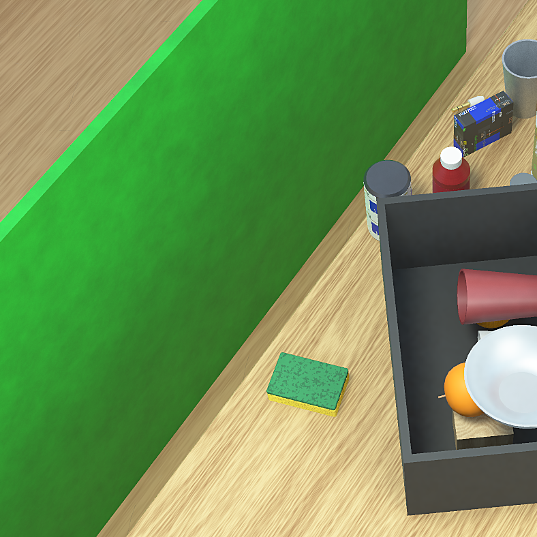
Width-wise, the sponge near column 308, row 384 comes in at 0.2 ft.
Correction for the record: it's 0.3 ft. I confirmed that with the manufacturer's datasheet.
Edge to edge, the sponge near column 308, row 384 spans 0.3 ft.
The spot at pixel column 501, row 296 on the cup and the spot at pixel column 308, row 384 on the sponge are 1.3 ft apart.
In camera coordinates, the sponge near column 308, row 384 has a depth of 7.9 ft.
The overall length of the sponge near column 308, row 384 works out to 0.4 ft.
